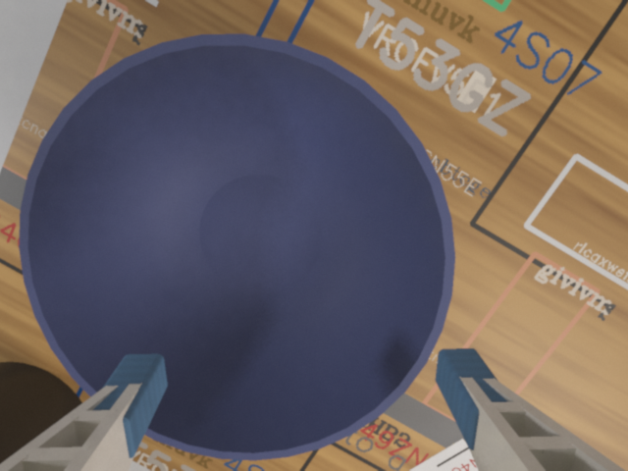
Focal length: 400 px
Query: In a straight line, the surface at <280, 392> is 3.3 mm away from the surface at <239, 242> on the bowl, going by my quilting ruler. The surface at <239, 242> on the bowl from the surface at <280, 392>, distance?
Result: Roughly 64 mm. The 3.3 mm figure must have the wrong number or unit.
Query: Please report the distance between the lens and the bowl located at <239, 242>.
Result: 176 mm
